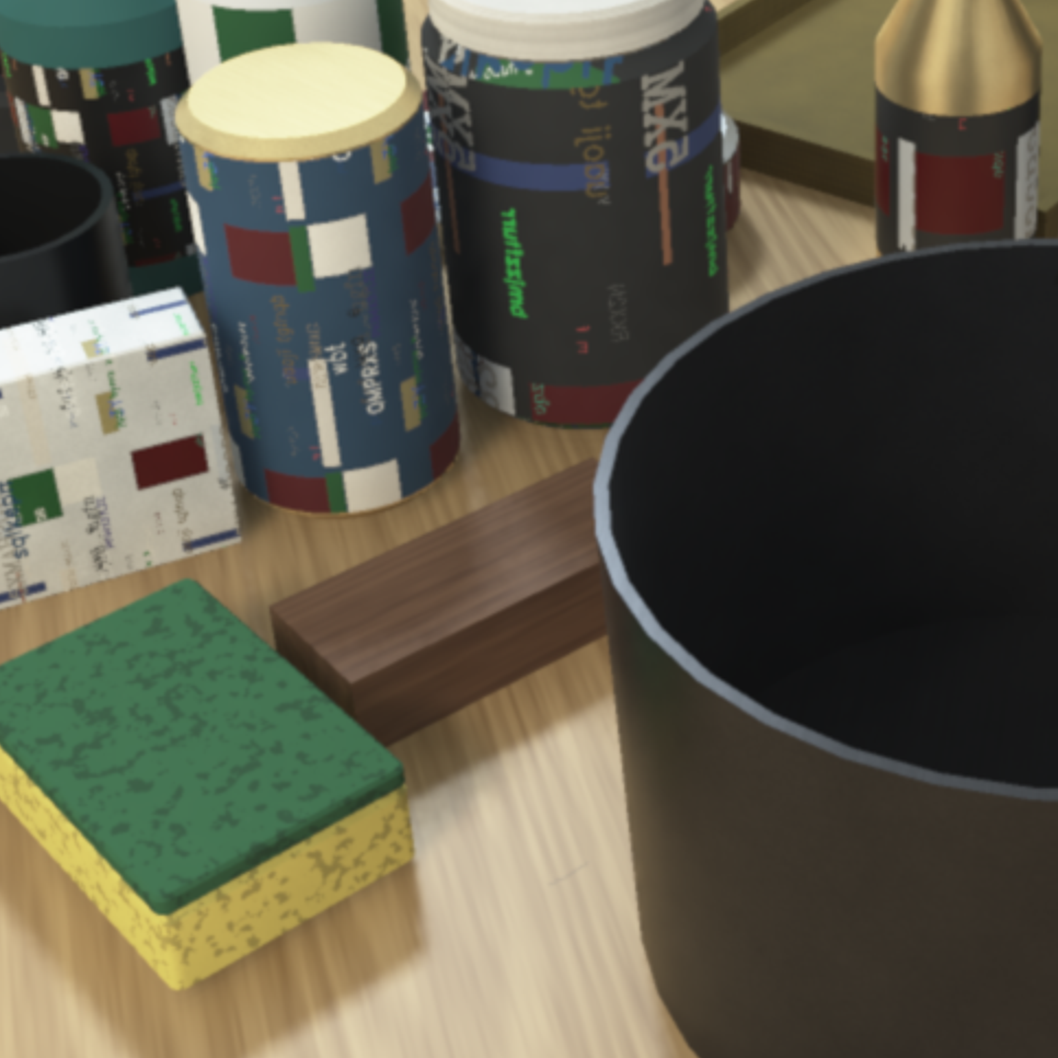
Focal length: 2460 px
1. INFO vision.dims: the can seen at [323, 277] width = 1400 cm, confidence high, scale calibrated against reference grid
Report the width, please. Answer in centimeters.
It looks closer to 6 cm, so I'd double-check that 1400 cm.
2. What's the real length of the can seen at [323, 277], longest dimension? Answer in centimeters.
13 cm
